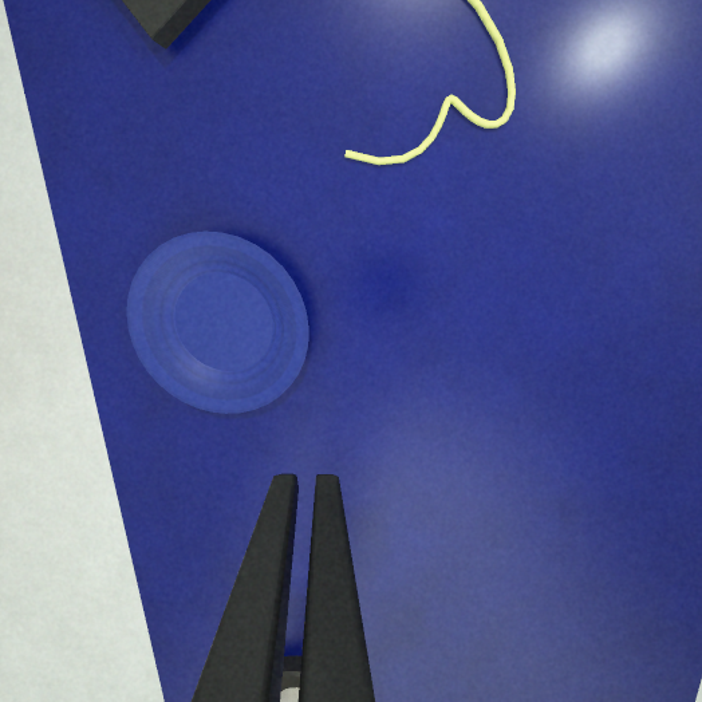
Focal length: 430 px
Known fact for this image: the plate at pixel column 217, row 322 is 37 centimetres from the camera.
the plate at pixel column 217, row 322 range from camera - 37 centimetres
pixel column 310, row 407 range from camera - 39.2 centimetres
